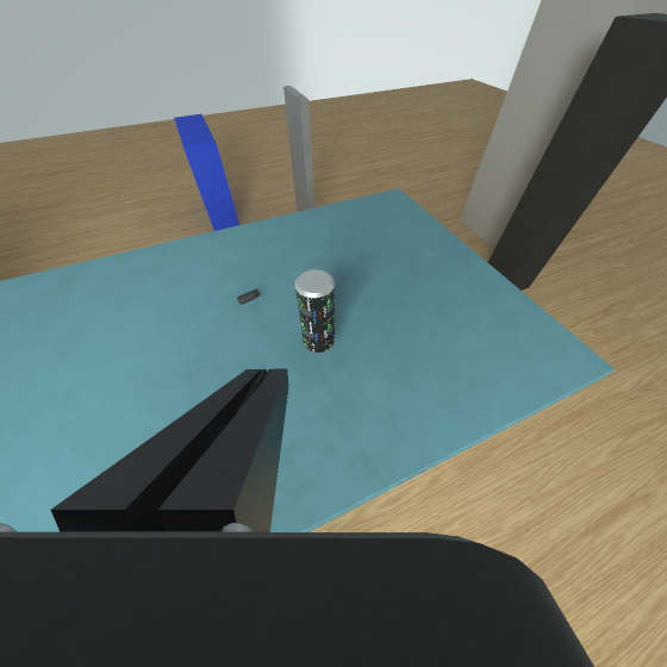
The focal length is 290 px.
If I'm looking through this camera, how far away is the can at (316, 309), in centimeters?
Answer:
Approximately 38.5 centimeters.
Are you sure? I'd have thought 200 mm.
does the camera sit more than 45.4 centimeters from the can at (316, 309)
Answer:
No
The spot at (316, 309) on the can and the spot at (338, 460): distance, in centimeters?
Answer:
My estimate is 19.8 centimeters.
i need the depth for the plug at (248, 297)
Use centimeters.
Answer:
It's 53.3 centimeters away.
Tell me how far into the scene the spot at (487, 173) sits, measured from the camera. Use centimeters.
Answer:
About 186.9 centimeters.
